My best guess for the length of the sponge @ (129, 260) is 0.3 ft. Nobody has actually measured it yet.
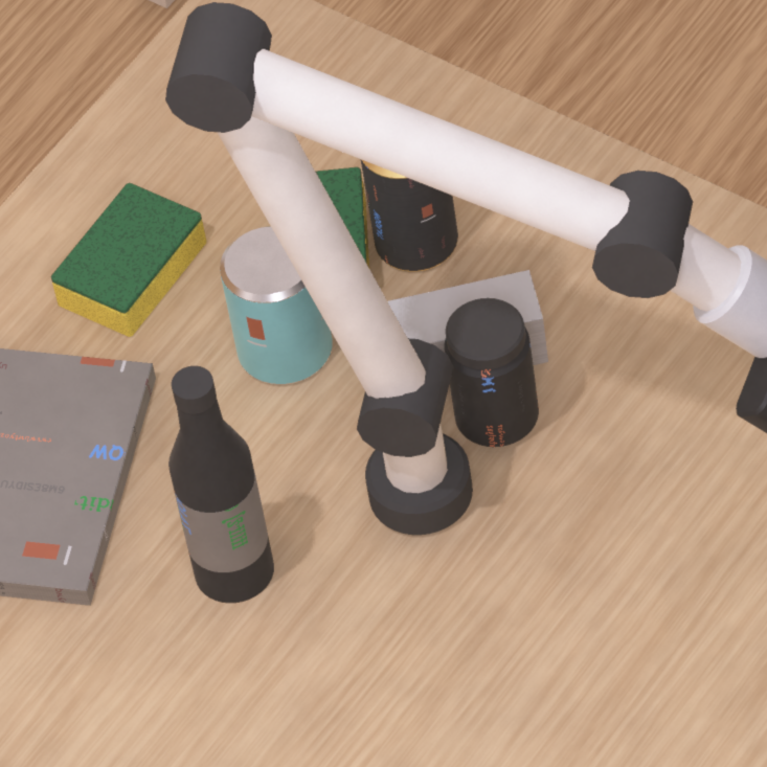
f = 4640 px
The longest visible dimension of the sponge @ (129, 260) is 0.4 ft.
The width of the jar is 0.2 ft.
